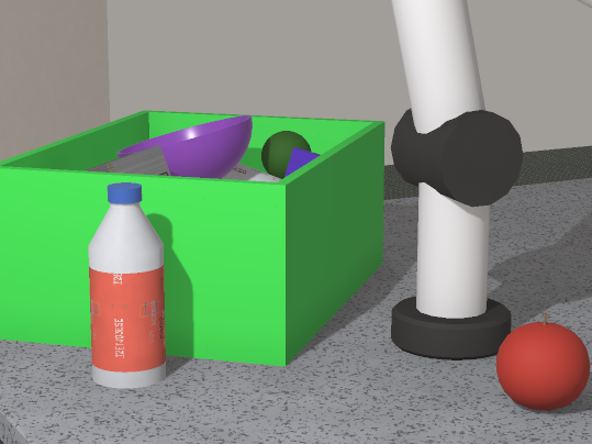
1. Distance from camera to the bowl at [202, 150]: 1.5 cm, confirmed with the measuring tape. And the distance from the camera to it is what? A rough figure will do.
Roughly 1.5 m. The 1.5 cm figure must have the wrong number or unit.
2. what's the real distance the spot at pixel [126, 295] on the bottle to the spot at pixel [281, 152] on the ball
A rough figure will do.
0.4 m.
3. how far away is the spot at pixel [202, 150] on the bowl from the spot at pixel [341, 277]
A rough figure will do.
0.2 m.
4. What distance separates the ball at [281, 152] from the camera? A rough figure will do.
1.6 m.
